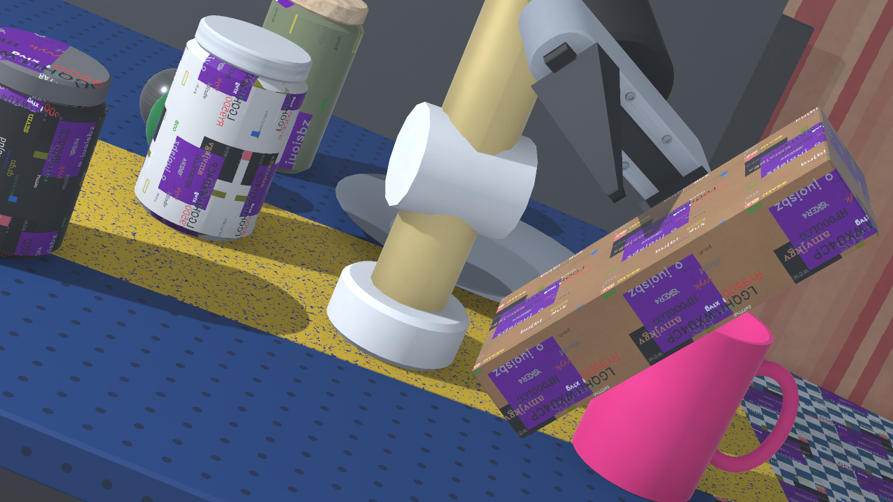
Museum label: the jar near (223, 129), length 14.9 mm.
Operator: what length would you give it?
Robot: That 14.9 mm doesn't fit this picture. I'd estimate 14.9 centimetres.
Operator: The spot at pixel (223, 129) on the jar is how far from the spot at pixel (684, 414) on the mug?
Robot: 34.9 centimetres.
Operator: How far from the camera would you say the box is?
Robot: 60.4 centimetres.
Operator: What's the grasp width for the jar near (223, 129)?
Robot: 8.5 centimetres.
